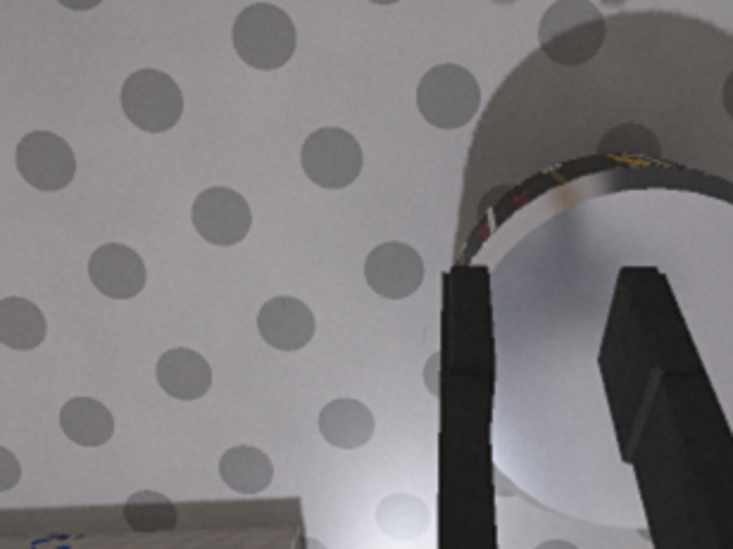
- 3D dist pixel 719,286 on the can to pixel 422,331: 7.7 centimeters
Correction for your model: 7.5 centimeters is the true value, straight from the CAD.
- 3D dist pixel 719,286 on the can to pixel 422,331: 7.5 centimeters
